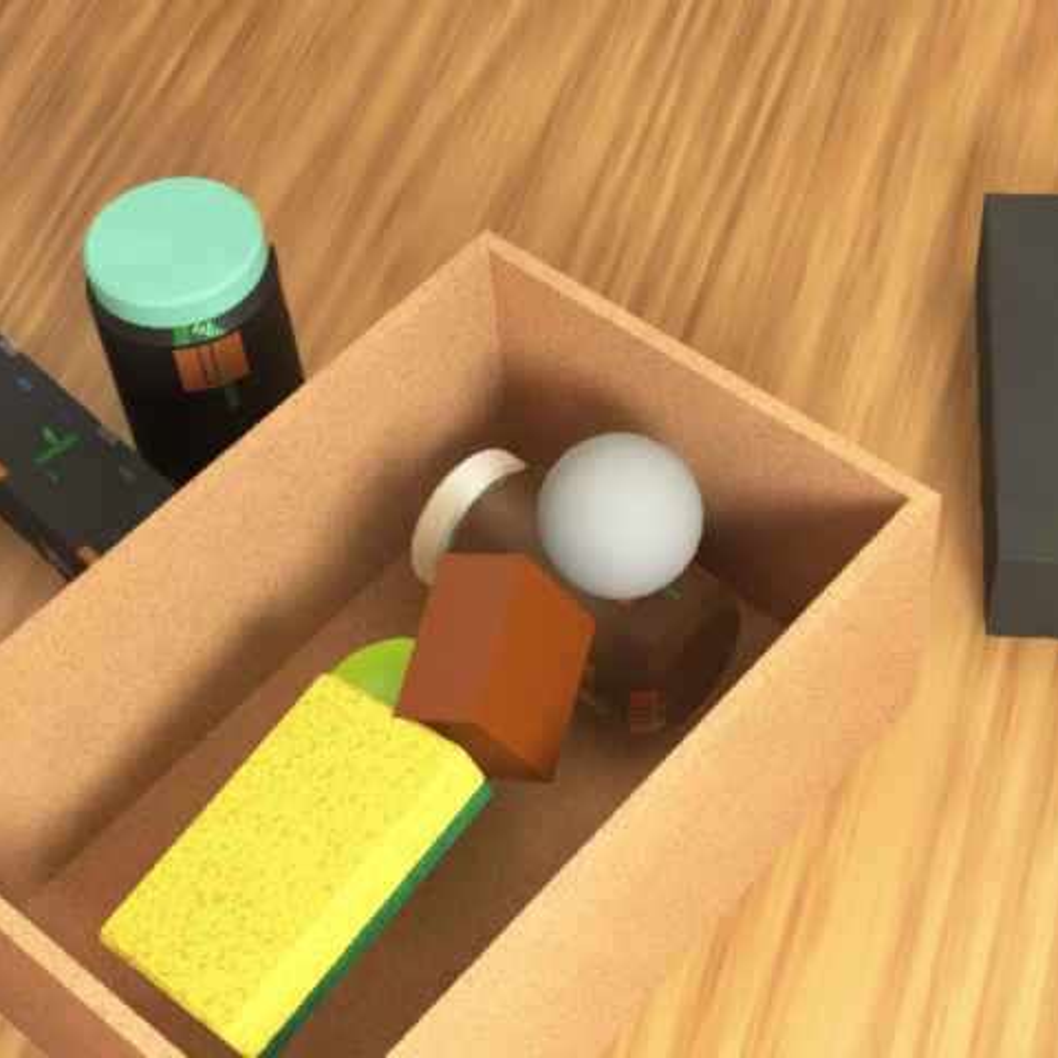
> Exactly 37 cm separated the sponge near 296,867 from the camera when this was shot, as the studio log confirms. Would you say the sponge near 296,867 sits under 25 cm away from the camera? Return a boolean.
false
